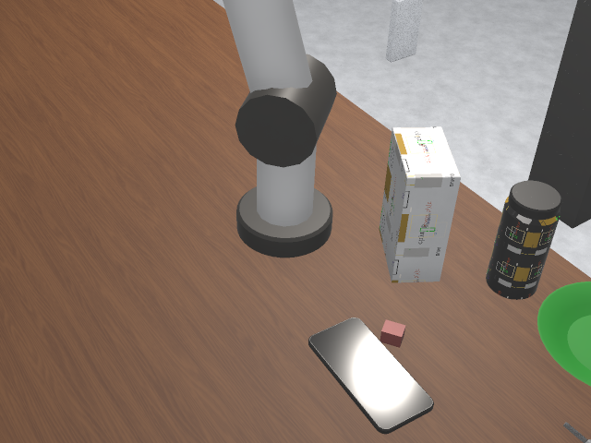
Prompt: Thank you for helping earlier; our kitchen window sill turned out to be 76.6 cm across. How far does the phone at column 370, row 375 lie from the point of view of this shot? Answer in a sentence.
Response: The camera depth at the phone at column 370, row 375 is 89 cm.

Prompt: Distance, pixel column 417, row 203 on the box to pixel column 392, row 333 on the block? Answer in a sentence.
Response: The Euclidean distance from pixel column 417, row 203 on the box to pixel column 392, row 333 on the block measures 15.6 cm.

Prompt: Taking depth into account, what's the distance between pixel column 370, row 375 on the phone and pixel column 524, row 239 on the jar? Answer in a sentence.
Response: Measured point to point, pixel column 370, row 375 on the phone and pixel column 524, row 239 on the jar are 24.2 cm apart.

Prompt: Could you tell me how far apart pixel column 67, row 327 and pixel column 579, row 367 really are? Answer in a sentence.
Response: The direct distance between pixel column 67, row 327 and pixel column 579, row 367 works out to 59.9 cm.

